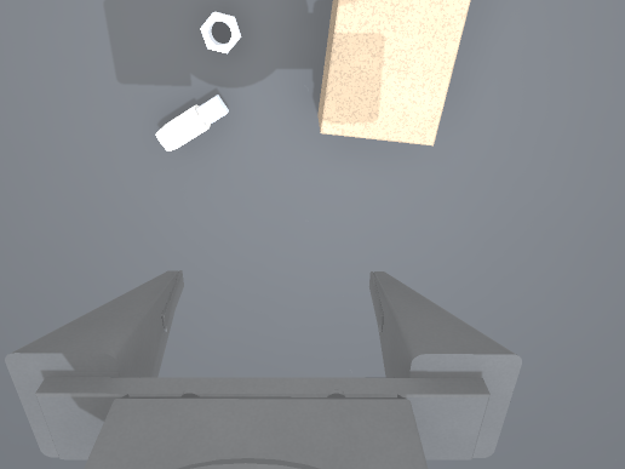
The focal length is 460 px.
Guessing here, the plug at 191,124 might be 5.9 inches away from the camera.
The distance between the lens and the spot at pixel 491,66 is 11 inches.
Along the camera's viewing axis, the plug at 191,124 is 10.9 inches out.
